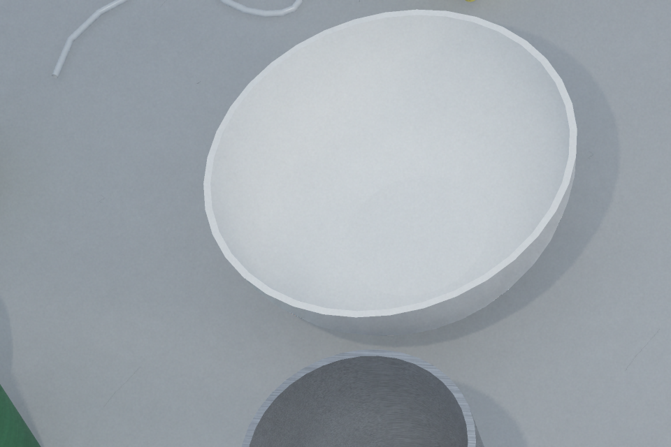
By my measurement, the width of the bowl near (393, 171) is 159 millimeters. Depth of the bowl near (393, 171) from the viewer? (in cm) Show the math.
Physical size = 15.9 cm, as given
Edge pixels: (267, 298), (525, 39)
Apparent size = √((525 − 267)² + (298 − 39)²) = 366 px
Focal length ≈ 2490 px
Depth = focal length × physical size / apparent size = 2490 × 15.9 / 366 = 108.2 cm
